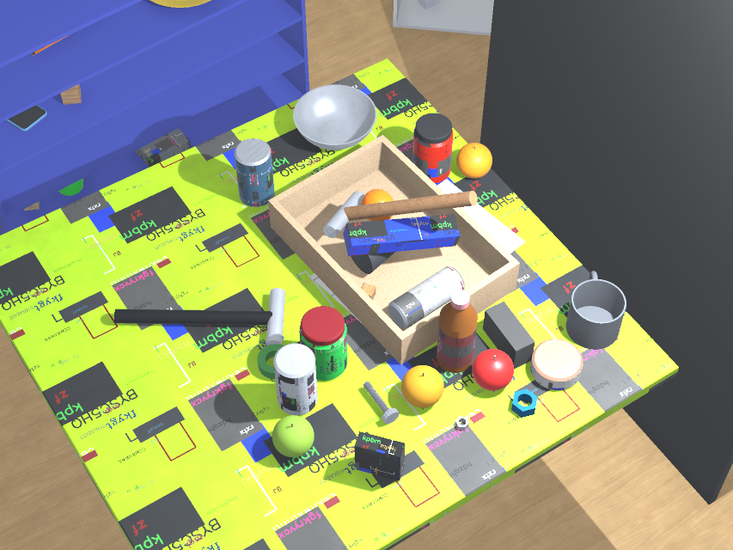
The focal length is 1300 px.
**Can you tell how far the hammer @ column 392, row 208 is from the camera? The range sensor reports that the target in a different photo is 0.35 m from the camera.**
The camera is 2.22 m from the hammer @ column 392, row 208.

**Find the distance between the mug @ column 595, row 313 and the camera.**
It's 2.26 m away.

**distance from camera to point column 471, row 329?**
Depth: 2.1 m.

